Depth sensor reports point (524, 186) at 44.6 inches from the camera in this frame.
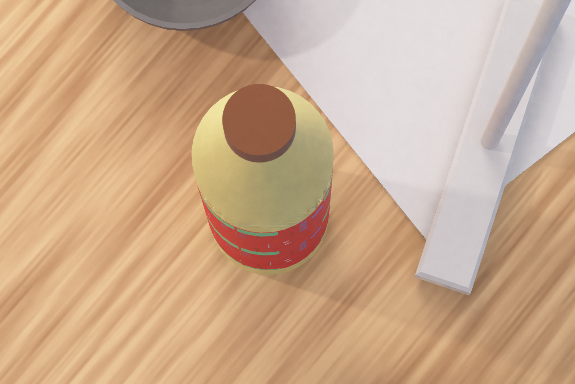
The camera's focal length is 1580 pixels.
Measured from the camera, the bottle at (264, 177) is 35.5 inches away.
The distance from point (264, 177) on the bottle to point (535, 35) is 6.7 inches.
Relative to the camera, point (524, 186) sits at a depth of 44.6 inches.
